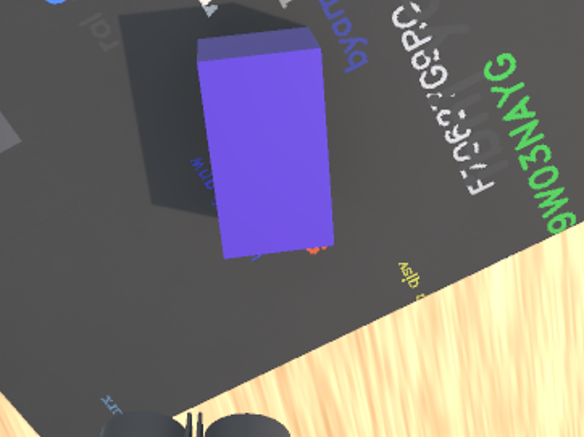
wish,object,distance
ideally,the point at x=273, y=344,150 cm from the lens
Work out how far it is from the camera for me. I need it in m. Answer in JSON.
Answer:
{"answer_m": 0.234}
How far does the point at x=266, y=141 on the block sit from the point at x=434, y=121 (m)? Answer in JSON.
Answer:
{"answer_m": 0.054}
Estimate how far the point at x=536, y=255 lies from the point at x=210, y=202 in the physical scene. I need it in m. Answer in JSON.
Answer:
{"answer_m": 0.11}
